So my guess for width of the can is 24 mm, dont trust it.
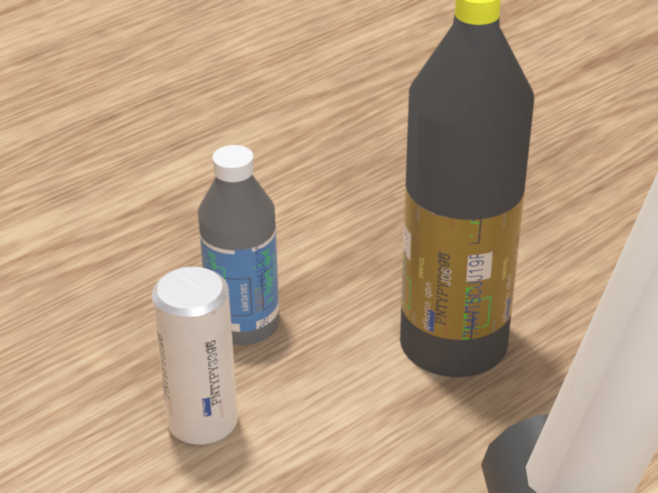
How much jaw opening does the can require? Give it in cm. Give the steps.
Depth ~ 90.5 cm
Edges: (159, 360), (232, 351)
Size in pixels = sqrt((232 - 159)**2 + (360 - 351)**2) = 74 px
Focal length ~ 1270 px
True size = depth * size in pixels / focal length = 90.5 * 74 / 1270 = 5.3 cm
